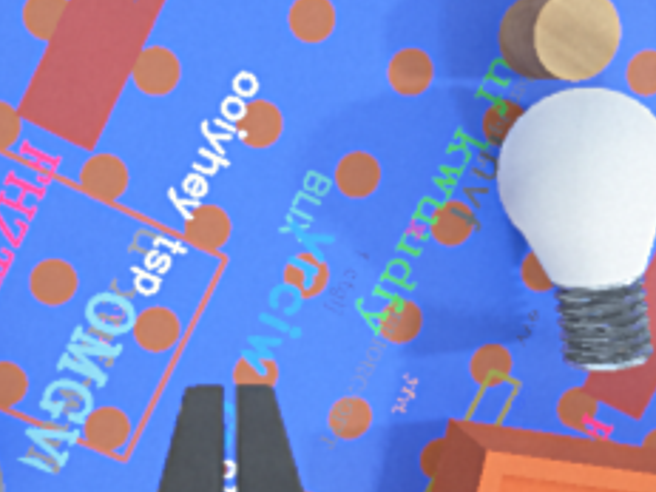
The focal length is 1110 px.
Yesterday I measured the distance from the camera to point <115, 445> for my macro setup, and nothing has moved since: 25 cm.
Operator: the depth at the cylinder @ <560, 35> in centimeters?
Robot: 24.2 centimetres
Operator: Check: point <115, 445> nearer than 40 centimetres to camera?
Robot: Yes
